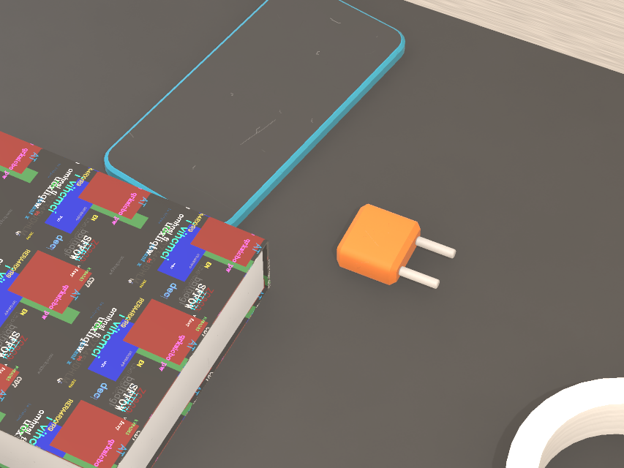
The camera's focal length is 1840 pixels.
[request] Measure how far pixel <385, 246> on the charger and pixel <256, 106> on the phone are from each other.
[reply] Somewhere around 10.9cm.
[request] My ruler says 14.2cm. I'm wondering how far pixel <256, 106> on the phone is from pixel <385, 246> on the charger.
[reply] It's 14.2cm.
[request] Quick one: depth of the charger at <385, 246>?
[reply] 108.4cm from the camera.
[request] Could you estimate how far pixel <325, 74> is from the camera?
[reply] That's 117.9cm.
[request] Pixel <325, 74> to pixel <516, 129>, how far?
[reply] Straight line: 12.7cm.
